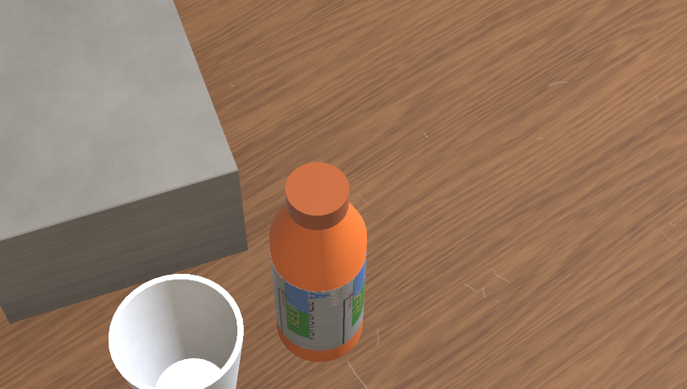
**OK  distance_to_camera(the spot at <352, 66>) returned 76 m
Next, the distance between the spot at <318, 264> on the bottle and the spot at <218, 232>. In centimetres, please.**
11.4 cm

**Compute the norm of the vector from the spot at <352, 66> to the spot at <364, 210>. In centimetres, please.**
11.3 cm

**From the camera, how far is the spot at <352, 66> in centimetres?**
I think there's been a mix-up: it looks like 75.5 cm, not 76 m.

